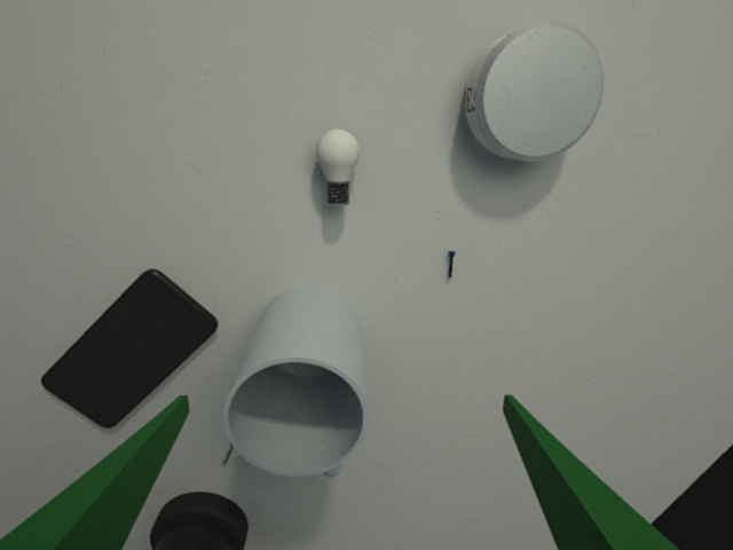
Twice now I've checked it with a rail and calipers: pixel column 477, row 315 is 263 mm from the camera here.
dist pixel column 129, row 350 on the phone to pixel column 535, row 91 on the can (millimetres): 259
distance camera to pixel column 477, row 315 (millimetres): 263
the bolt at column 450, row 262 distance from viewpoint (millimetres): 247
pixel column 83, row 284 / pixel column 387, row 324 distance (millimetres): 177
